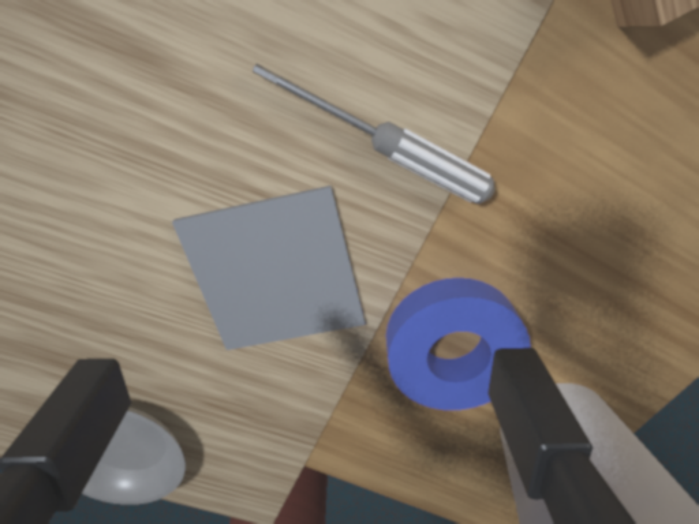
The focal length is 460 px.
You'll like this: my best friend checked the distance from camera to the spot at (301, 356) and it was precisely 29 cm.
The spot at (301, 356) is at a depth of 29 cm.
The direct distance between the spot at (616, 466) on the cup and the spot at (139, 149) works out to 28.9 cm.
